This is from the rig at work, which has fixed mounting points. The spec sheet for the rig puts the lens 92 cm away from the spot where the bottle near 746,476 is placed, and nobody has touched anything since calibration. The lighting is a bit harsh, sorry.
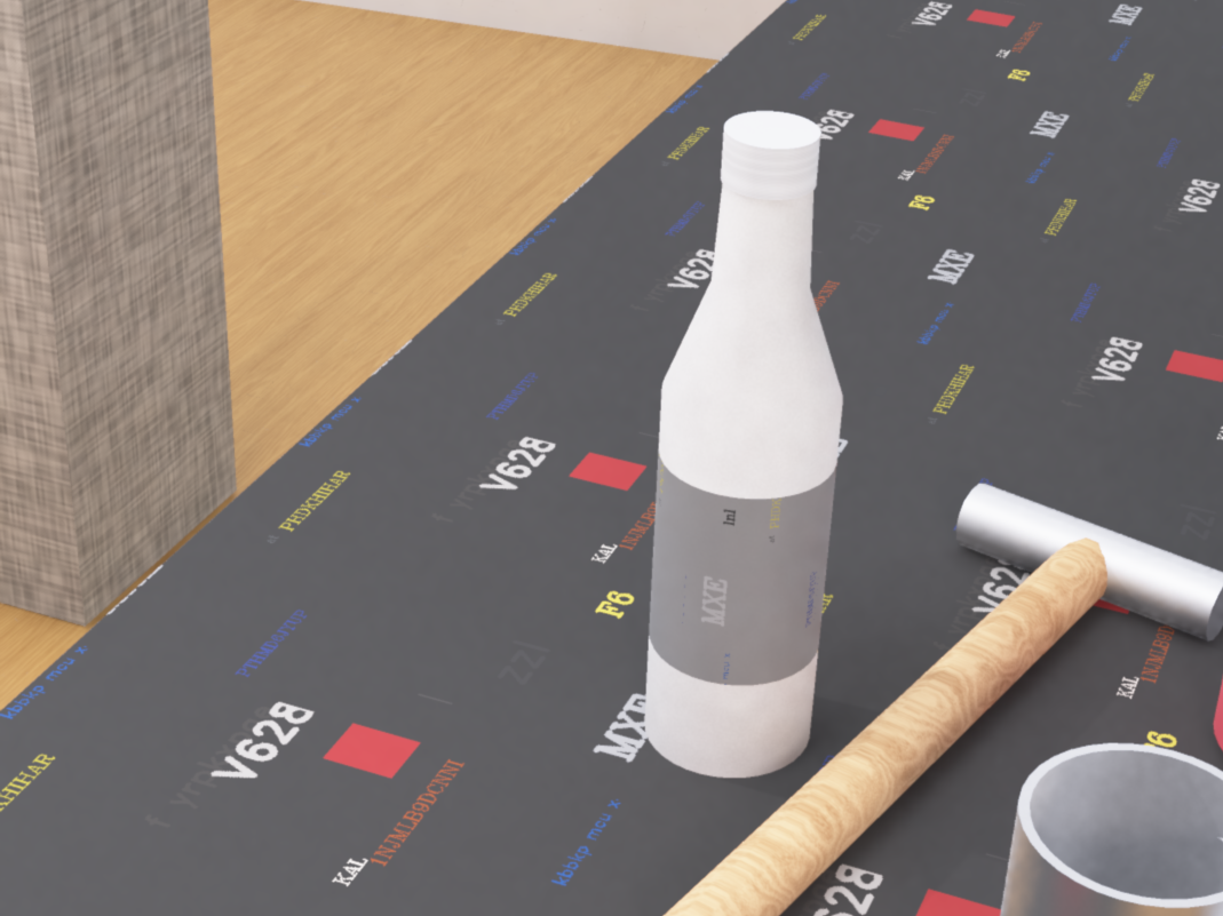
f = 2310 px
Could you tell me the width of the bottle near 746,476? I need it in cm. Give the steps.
Distance from the camera ≈ 92.0 cm (from the question)
Edges: (660, 437), (837, 452)
Apparent size = √((837 − 660)² + (452 − 437)²) = 178 px
True size = distance from the camera × apparent size ÷ focal length = 92.0 × 178 ÷ 2310 = 7.1 cm
